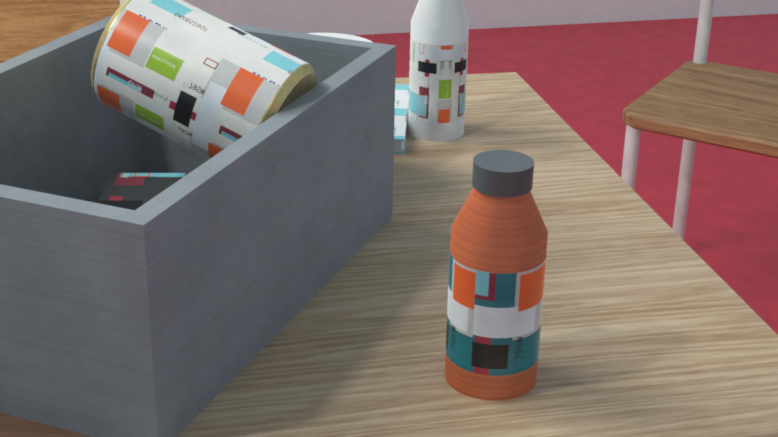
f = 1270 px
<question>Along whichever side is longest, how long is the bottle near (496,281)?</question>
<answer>Looks like 12.9 cm.</answer>
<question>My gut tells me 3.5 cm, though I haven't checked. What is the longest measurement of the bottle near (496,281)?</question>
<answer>It comes to about 12.9 cm.</answer>
